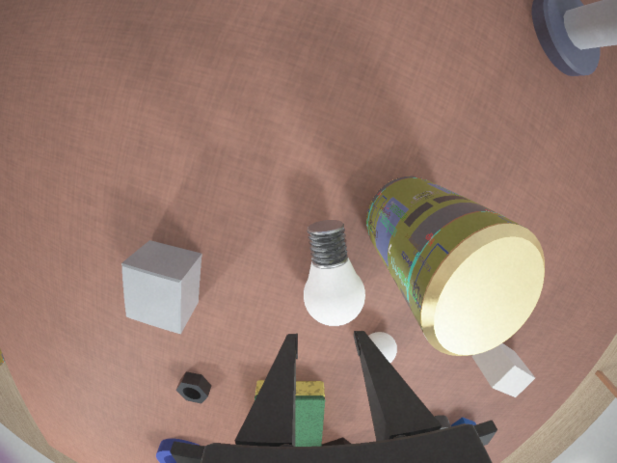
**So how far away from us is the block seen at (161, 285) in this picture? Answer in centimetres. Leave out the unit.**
18

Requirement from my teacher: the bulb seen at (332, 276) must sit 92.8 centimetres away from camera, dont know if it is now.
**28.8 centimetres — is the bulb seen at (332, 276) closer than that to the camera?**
Yes

